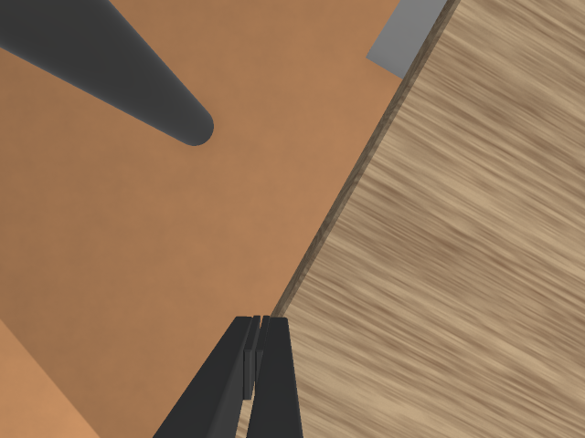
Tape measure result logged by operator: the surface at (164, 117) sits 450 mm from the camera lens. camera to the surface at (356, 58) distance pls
The depth of the surface at (356, 58) is 682 mm.
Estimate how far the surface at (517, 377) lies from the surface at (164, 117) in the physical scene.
The Euclidean distance from the surface at (164, 117) to the surface at (517, 377) measures 428 mm.
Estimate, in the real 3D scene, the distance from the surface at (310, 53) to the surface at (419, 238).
The direct distance between the surface at (310, 53) and the surface at (419, 238) works out to 612 mm.
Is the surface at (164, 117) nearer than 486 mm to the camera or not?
yes
